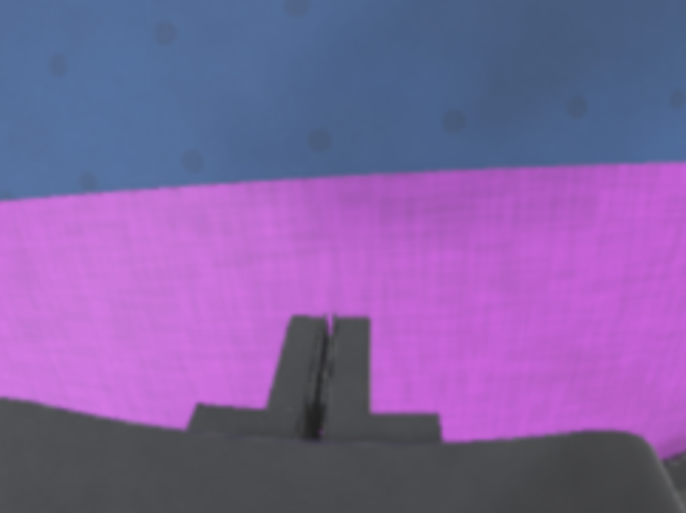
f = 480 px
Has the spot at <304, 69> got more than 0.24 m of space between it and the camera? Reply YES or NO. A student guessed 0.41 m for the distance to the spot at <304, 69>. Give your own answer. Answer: NO
